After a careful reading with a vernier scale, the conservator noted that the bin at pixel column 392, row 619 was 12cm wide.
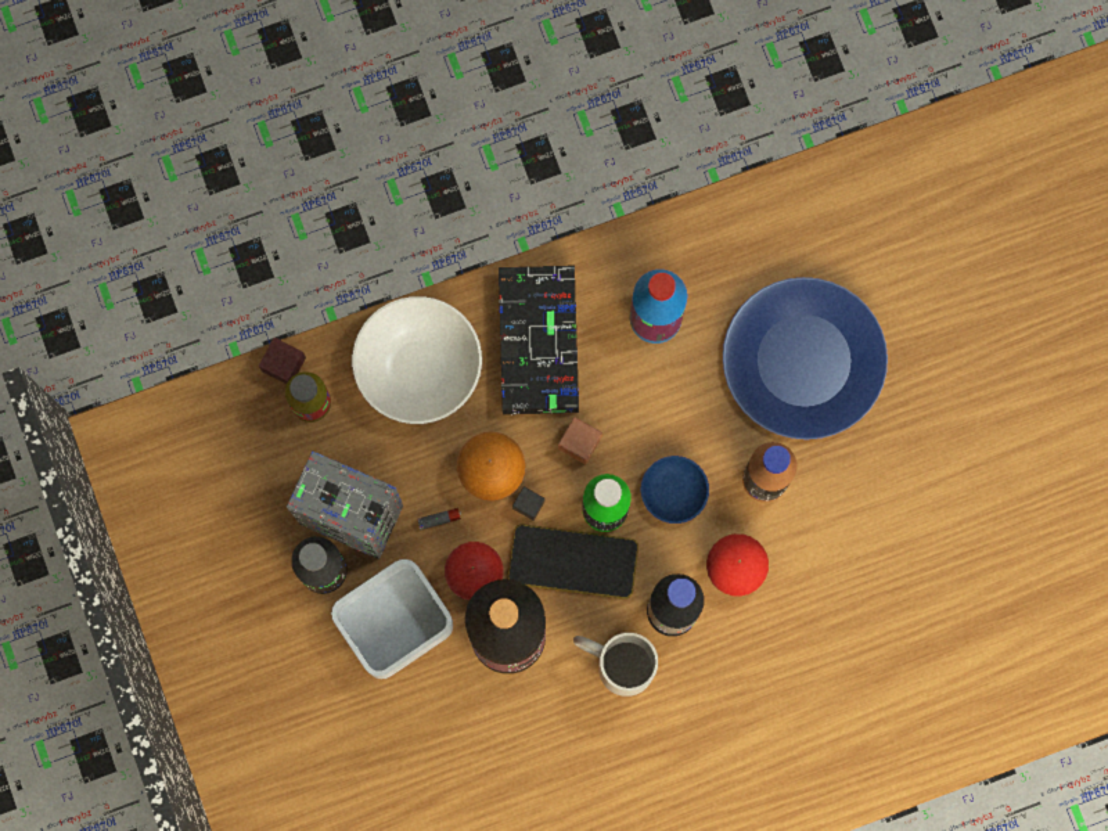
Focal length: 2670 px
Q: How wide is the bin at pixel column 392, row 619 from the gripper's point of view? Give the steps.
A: Real size ~ 12.0 cm (from the question)
Answer: 12.0 cm
